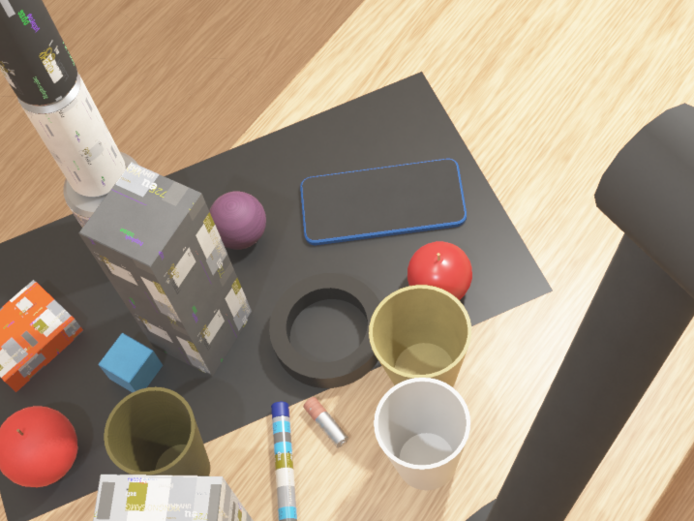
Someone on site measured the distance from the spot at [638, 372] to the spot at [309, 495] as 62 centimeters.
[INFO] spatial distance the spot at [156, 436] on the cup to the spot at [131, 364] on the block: 9.1 centimeters
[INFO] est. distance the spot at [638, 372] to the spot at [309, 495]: 62 centimeters
